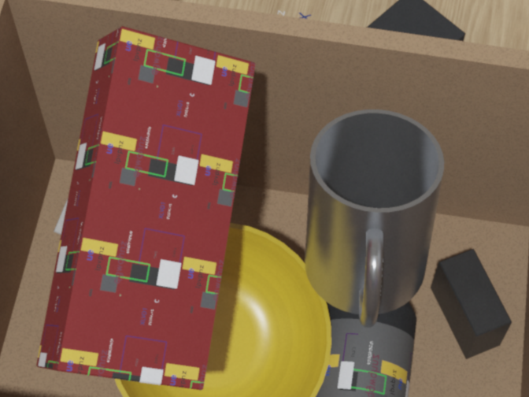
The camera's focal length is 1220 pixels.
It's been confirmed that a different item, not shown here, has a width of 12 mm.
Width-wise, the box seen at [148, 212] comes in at 91 mm.
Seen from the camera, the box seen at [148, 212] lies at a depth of 672 mm.
